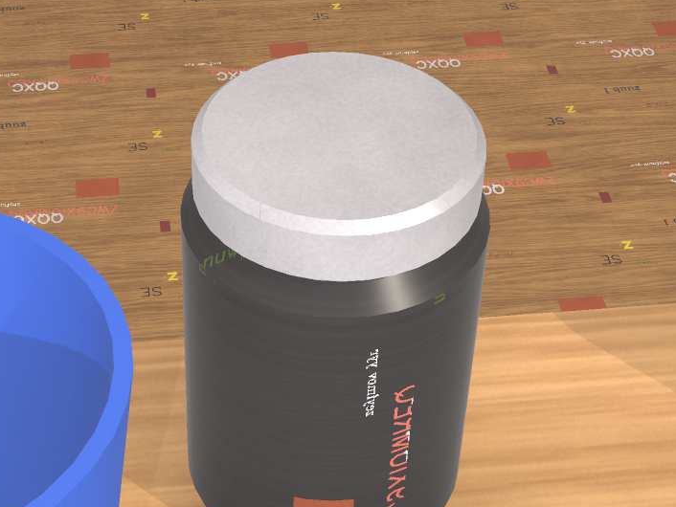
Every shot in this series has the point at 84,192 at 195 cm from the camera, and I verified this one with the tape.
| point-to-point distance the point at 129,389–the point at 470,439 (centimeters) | 18 |
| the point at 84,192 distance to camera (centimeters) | 195 |
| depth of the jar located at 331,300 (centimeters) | 36 |
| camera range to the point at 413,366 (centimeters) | 38 |
